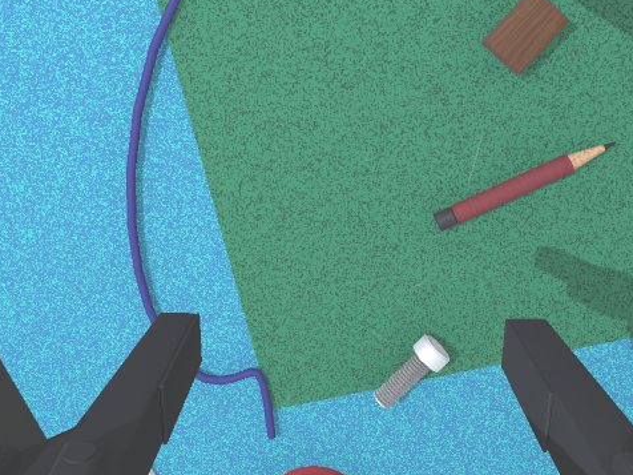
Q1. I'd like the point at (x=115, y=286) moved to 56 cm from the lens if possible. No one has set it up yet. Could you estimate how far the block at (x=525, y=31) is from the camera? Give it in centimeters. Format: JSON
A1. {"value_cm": 37}

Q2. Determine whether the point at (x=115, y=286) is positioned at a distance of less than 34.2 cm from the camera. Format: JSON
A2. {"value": false}

